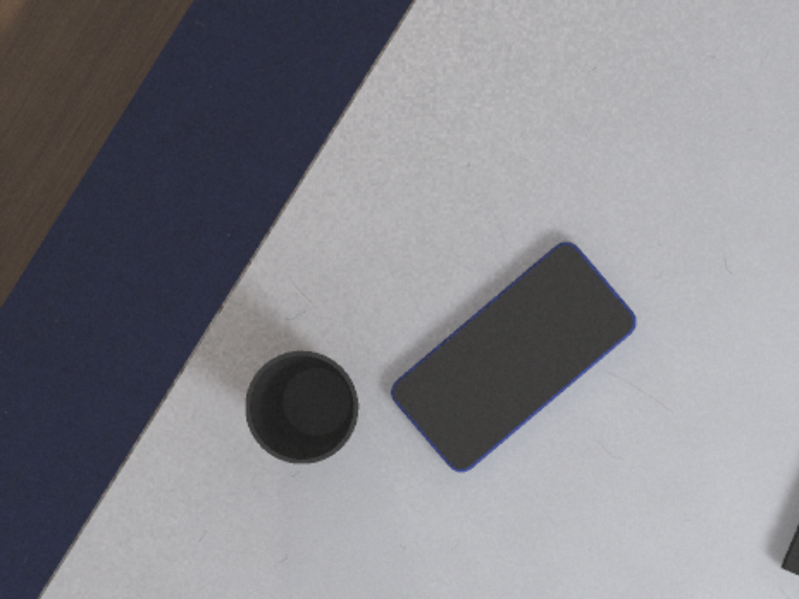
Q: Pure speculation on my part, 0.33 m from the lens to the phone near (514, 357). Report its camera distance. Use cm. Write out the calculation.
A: True span ≈ 7.1 cm
Endpoints: (477, 314), (550, 400)
Span in the image = √((550 - 477)² + (400 - 314)²) = 113 px
Focal length ≈ 4440 px
Distance from the camera = focal length × true span / span in the image = 4440 × 7.1 / 113 = 279.0 cm
